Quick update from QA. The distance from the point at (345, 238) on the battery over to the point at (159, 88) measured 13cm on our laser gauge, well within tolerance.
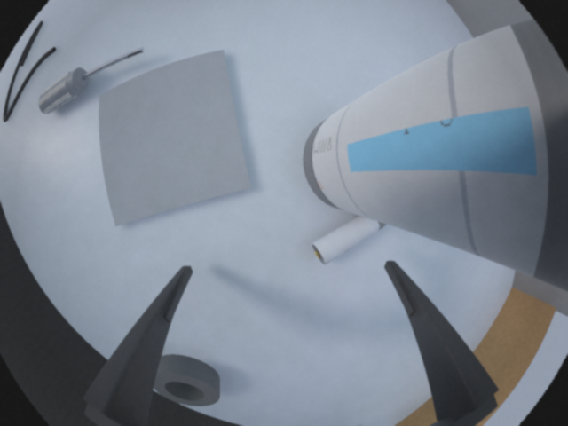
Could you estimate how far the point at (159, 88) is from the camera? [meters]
0.075

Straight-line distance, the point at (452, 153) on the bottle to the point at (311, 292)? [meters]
0.112

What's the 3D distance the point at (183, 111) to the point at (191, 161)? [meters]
0.028

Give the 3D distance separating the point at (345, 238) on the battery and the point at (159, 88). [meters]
0.13

